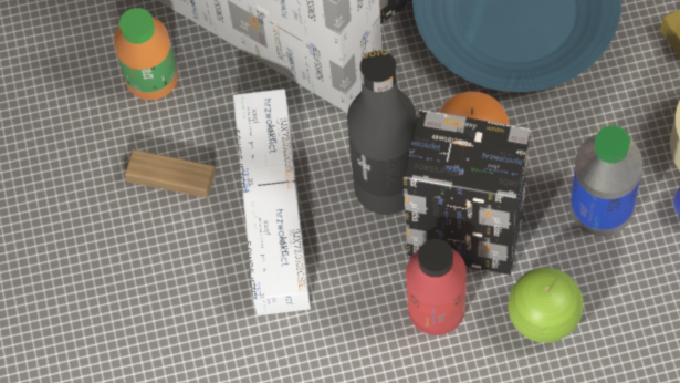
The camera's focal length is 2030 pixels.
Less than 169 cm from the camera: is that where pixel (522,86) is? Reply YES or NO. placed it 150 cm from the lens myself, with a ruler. YES
